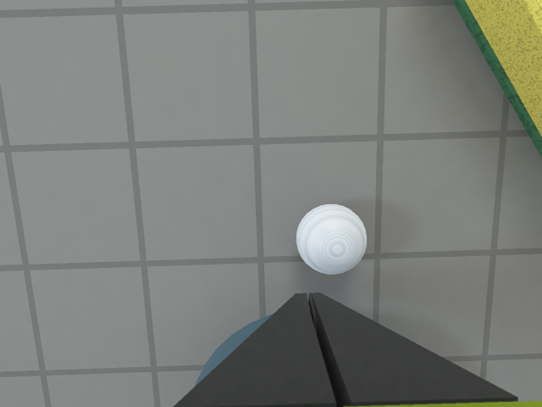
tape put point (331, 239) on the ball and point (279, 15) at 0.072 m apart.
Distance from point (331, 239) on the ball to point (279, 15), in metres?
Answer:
0.072
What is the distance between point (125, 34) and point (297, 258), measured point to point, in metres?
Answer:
0.093
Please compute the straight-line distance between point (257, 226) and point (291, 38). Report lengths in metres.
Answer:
0.063
